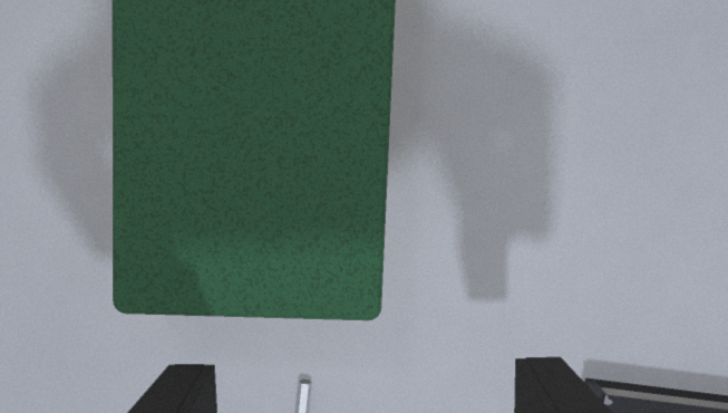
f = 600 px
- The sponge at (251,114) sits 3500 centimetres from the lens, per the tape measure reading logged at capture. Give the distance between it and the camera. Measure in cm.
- It looks closer to 14.2 centimetres, so I'd double-check that 3500 centimetres.
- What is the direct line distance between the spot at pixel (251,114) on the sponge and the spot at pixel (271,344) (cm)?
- around 7.1 centimetres
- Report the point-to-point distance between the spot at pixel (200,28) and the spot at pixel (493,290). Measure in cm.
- around 10.7 centimetres
